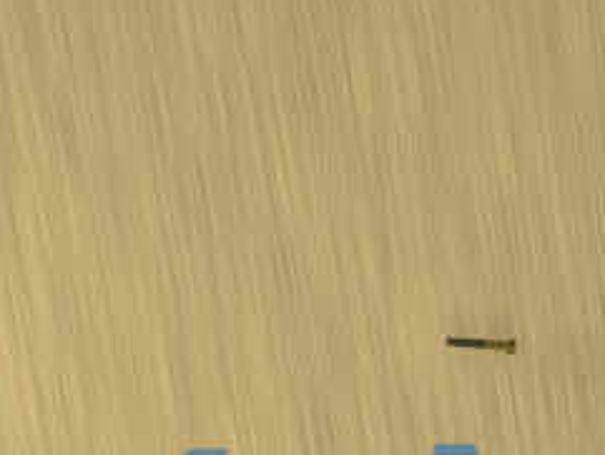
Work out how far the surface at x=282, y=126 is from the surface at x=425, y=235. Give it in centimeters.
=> 5.5 centimeters
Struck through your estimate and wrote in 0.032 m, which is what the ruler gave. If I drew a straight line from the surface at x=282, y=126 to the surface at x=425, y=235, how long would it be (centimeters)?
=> 3.2 centimeters
